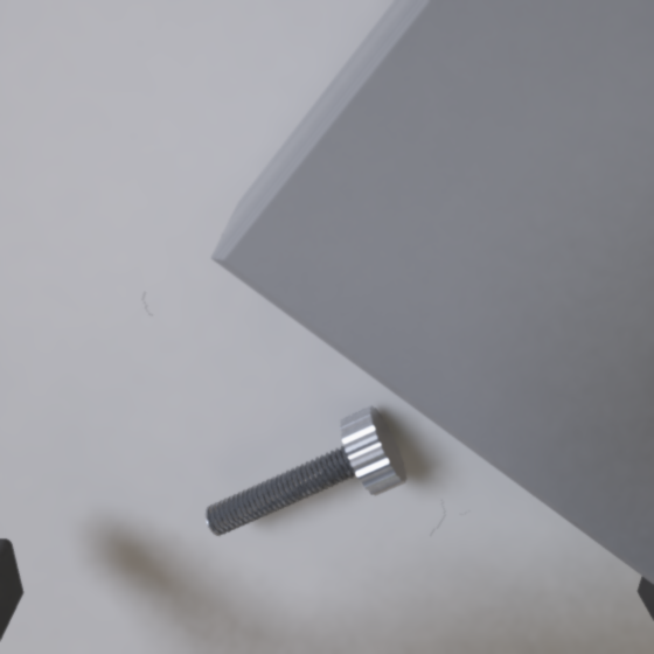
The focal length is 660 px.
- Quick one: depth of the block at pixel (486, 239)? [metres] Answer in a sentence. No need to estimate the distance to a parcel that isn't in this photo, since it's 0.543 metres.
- It's about 0.076 metres away.
